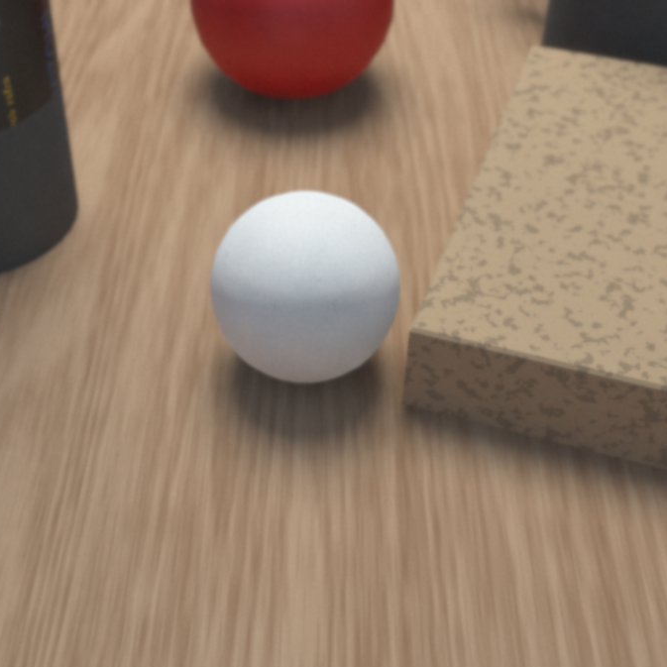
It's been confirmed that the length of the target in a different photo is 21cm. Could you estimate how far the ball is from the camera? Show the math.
Real size ≈ 4.1 cm
Edges: (221, 245), (390, 329)
Size in pixels = √((390 − 221)² + (329 − 245)²) = 189 px
Focal length ≈ 1160 px
Depth = focal length × real size / size in pixels = 1160 × 4.1 / 189 = 25.2 cm
